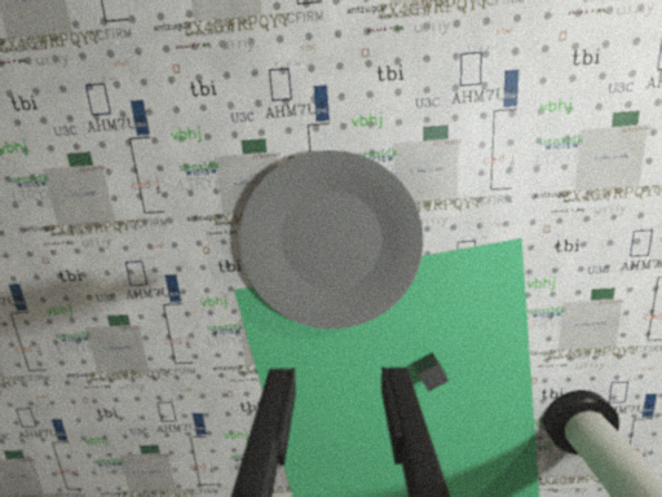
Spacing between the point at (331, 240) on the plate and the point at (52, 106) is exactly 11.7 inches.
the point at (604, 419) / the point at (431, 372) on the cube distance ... 7.7 inches.
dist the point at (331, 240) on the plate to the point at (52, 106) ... 11.7 inches.
